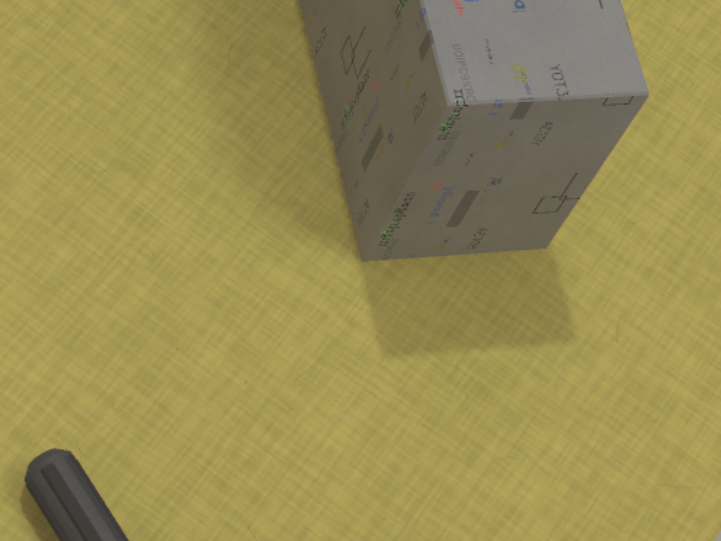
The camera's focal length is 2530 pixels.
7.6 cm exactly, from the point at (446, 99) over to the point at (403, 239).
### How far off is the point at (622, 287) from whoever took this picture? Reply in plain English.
The camera is 76.7 cm from the point at (622, 287).

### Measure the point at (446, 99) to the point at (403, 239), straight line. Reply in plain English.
That's given as 7.6 cm.

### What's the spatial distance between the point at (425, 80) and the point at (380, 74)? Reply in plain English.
I get 3.6 cm.

